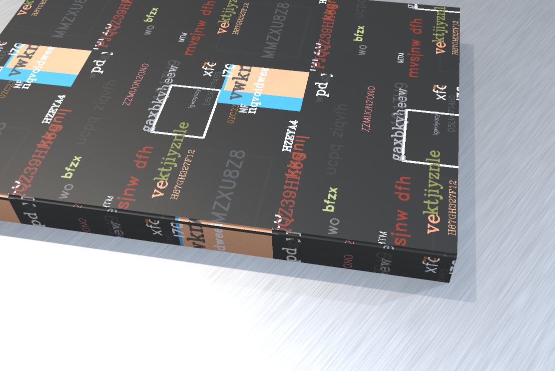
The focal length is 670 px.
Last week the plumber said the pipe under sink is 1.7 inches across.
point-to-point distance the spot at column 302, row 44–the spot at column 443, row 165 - 4 inches
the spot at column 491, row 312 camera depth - 9 inches
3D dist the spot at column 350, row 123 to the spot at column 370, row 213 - 2 inches
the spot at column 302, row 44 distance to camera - 12 inches
